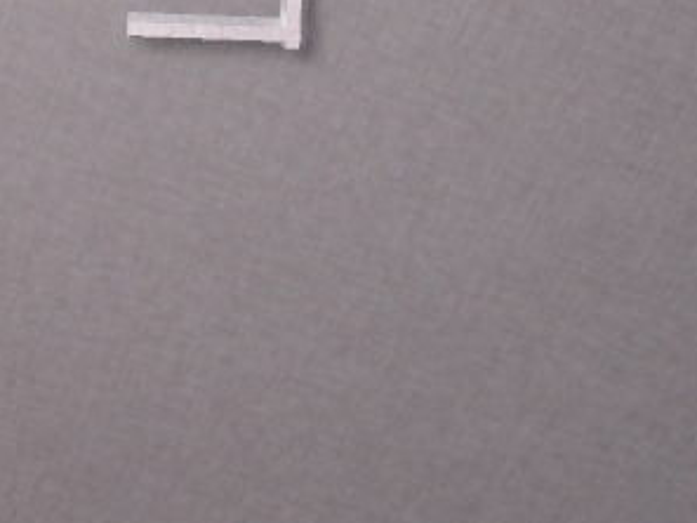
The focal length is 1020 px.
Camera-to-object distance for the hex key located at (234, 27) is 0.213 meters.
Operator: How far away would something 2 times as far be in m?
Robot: 0.426
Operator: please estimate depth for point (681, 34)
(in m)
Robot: 0.222
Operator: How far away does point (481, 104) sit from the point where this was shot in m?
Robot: 0.228
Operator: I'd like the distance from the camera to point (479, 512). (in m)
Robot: 0.28
